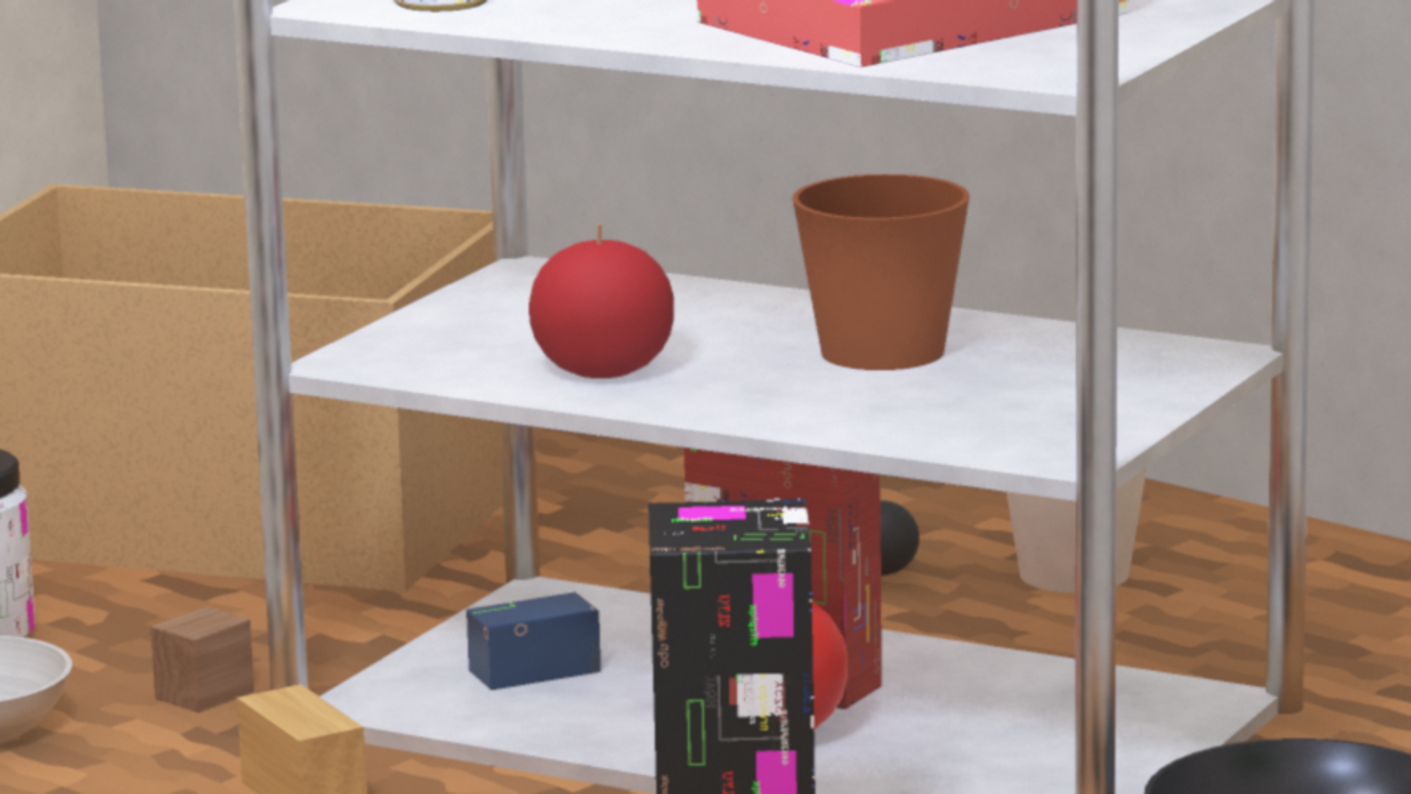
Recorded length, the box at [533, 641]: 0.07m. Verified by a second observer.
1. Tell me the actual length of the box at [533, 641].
Along its longest axis, the box at [533, 641] measures 0.07m.
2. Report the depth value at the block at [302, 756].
The z-distance from the camera to the block at [302, 756] is 2.54m.
